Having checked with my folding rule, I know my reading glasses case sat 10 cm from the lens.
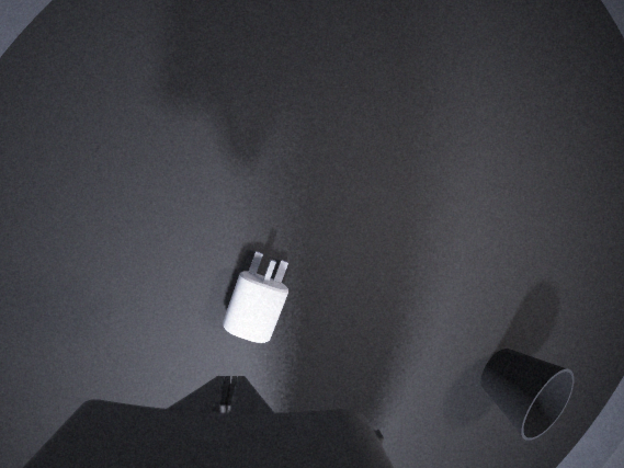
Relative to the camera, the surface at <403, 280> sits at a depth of 29 cm.
